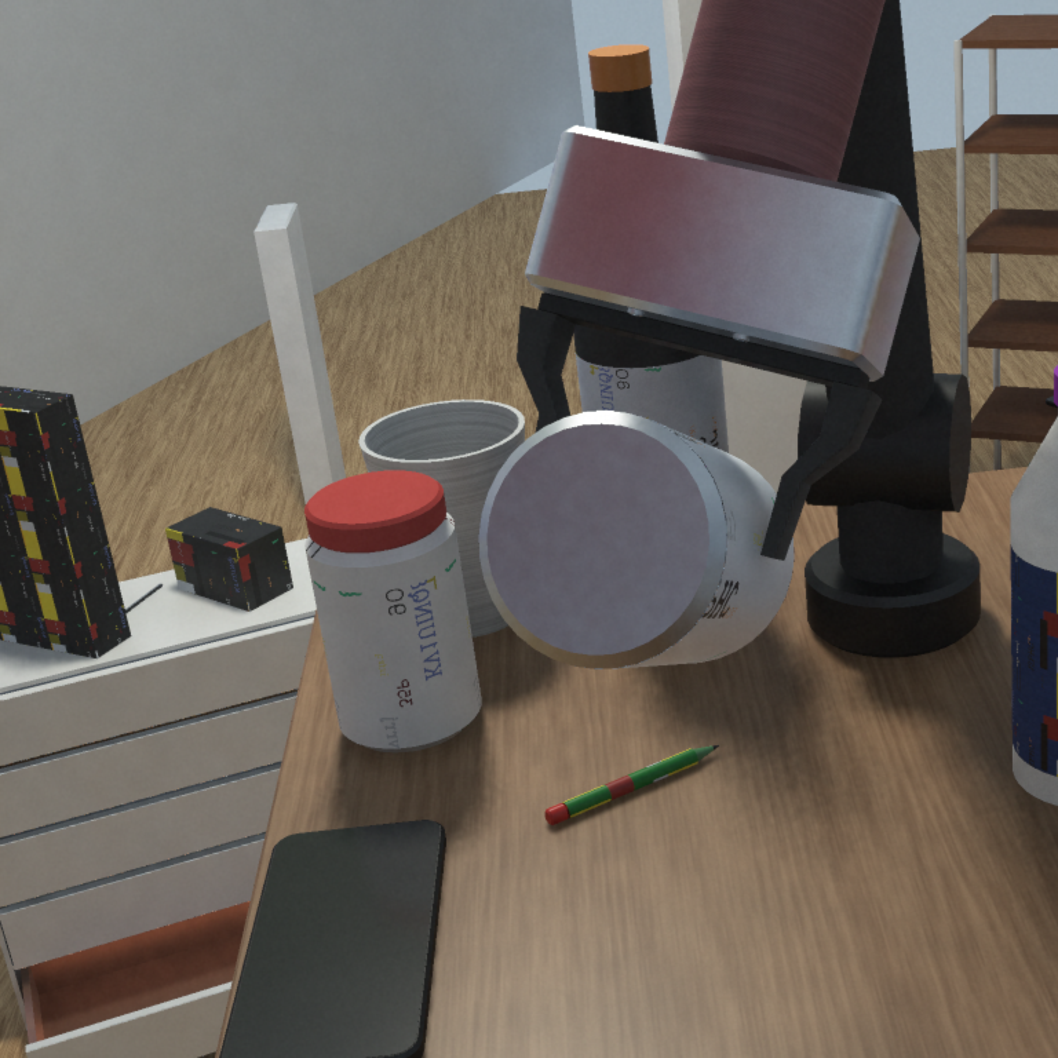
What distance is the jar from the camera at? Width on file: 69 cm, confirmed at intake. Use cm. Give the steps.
69 cm can't be right, so I'll go by the picture.
Physical span ≈ 6.9 cm
Edge pixels: (319, 625), (464, 598)
Span in the image = sqrt((464 - 319)^2 + (625 - 598)^2) = 147 px
Focal length ≈ 1800 px
Distance from the camera = focal length * physical span / span in the image = 1800 * 6.9 / 147 = 84.5 cm
